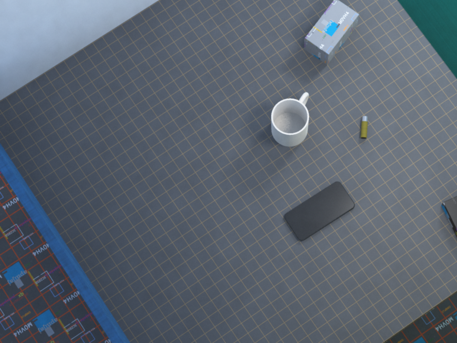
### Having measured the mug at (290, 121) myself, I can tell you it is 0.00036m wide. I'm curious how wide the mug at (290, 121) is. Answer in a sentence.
That 0.00036m doesn't fit this picture. I'd estimate 0.08m.

